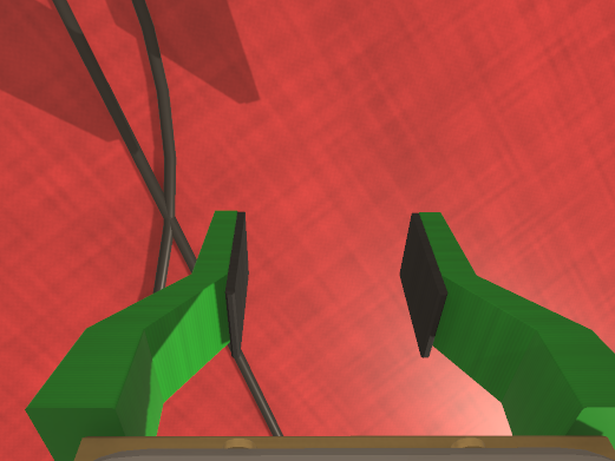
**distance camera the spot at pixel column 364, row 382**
roughly 18.6 cm

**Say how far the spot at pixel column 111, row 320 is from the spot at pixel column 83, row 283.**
roughly 7.3 cm

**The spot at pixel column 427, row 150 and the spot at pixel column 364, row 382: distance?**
roughly 9.2 cm

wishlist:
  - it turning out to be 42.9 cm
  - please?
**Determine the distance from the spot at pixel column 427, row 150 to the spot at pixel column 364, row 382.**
roughly 9.2 cm

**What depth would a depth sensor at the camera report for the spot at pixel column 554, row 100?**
roughly 16.9 cm

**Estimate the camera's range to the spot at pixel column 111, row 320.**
roughly 8.8 cm

